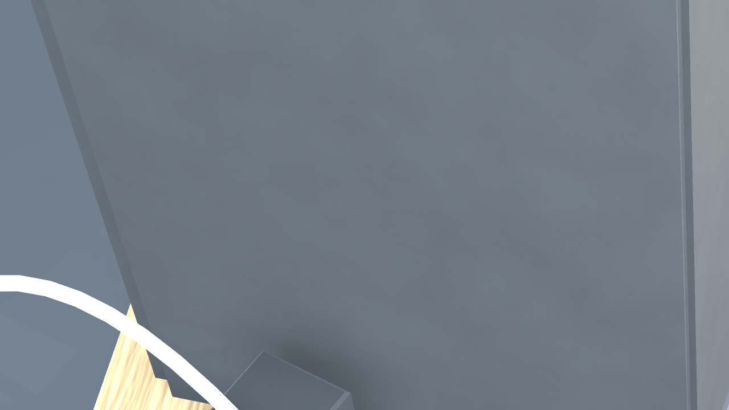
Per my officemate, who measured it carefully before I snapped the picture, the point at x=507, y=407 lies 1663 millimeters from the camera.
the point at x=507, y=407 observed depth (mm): 1663
